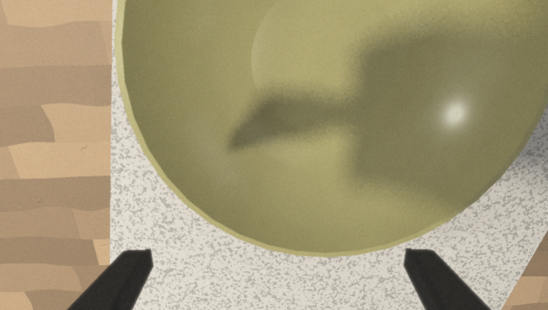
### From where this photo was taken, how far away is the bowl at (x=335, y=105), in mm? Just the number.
208

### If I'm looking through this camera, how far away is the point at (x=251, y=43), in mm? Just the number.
195

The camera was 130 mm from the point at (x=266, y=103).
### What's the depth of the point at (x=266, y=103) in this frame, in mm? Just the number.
130

